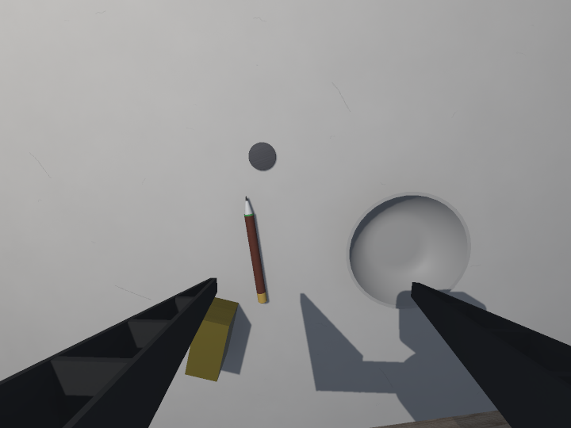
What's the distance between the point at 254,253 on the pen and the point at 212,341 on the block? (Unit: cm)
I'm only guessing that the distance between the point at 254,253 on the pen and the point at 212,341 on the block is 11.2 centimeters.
8.8 centimeters
